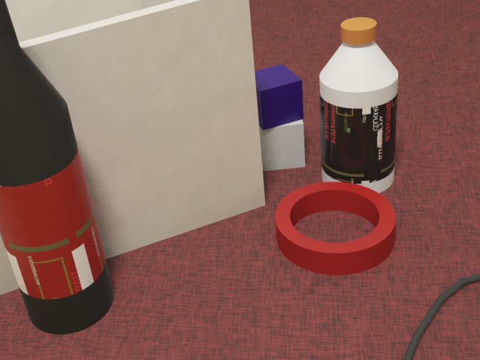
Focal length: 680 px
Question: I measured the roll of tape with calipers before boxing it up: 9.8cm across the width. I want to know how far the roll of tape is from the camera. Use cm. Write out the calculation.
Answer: Actual size: about 9.8 cm (as stated)
Opposite edges: (276, 228), (395, 228)
Apparent size = 395 - 276 = 119 px
Depth = focal length * actual size / apparent size = 680 * 9.8 / 119 = 56.0 cm
